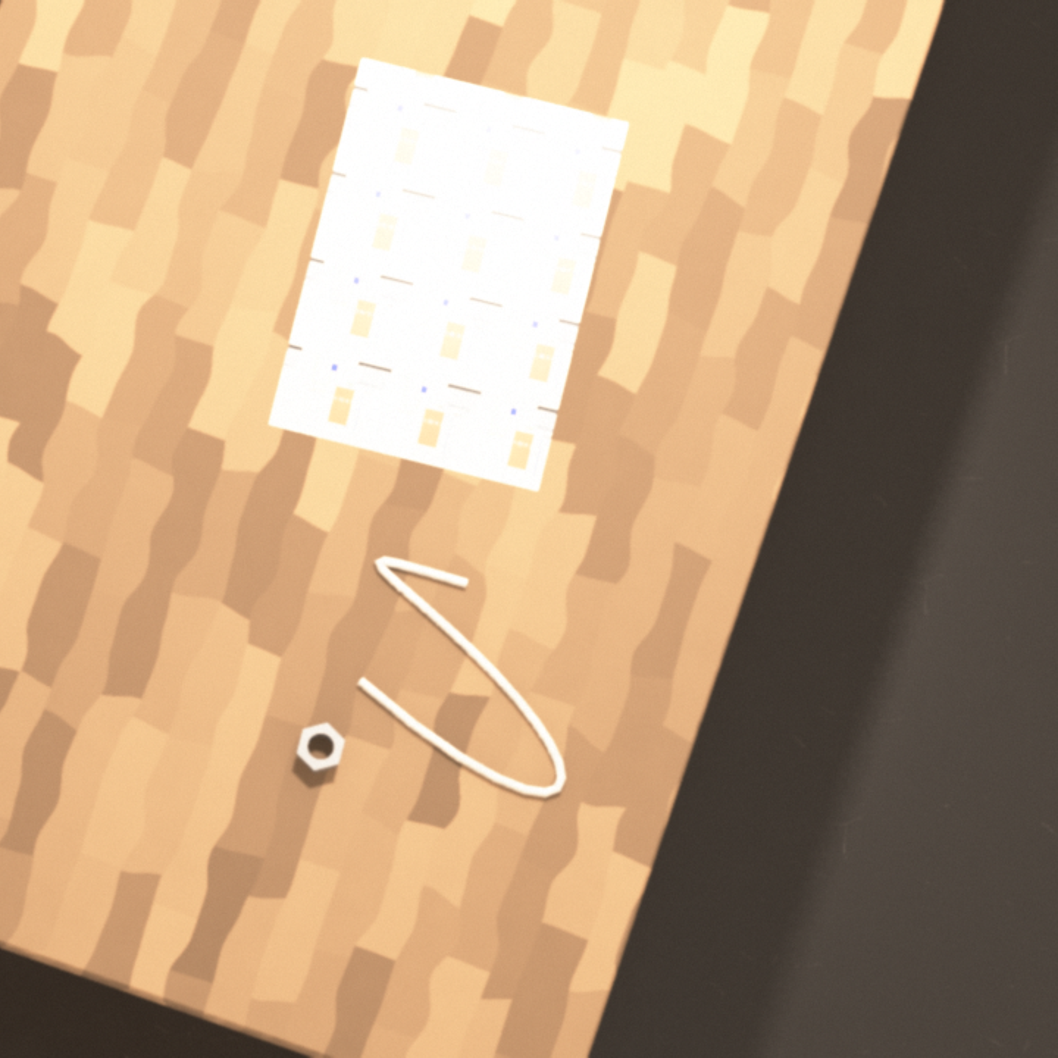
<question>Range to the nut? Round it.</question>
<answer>It's roughly 15 feet from the lens.</answer>
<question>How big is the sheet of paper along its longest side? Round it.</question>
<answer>1 foot or so.</answer>
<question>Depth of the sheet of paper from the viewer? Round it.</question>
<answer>Depth: 15 feet.</answer>
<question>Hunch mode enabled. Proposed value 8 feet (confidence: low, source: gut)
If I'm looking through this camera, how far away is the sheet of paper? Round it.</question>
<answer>Its depth is about 15 feet.</answer>
